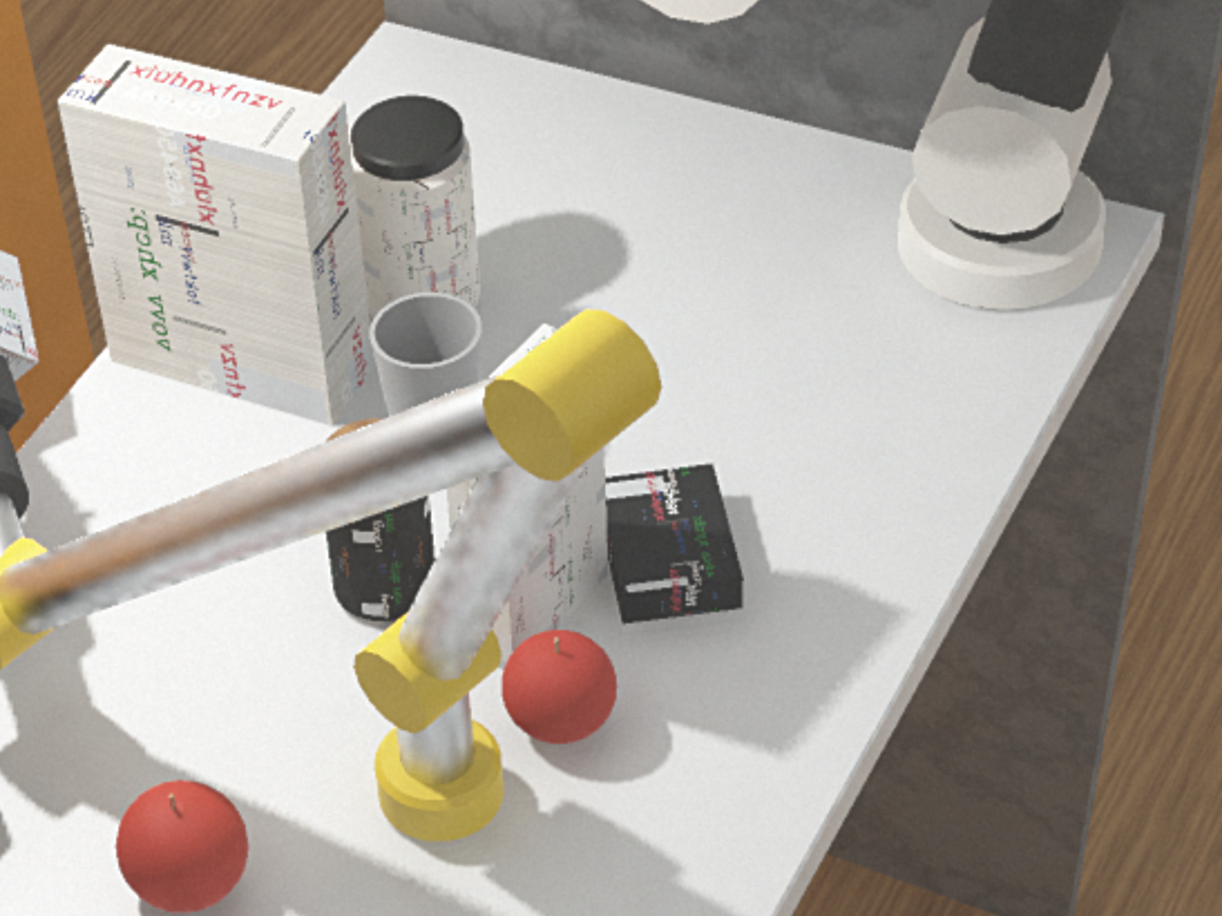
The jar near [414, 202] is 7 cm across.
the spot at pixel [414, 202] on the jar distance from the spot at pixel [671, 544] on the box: 27 cm
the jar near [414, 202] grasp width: 7 cm
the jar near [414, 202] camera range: 171 cm
